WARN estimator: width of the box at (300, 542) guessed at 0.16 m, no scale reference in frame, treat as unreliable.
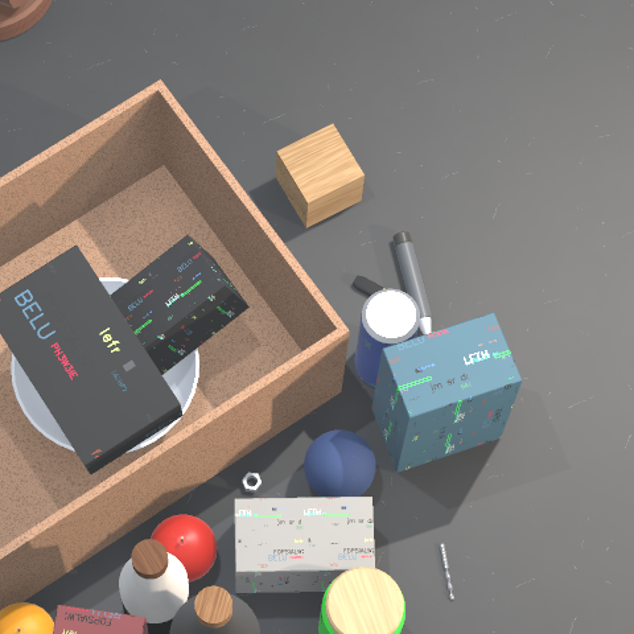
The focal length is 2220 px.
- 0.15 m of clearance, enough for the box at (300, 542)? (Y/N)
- Y.
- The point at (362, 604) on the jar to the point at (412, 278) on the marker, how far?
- 0.36 m.
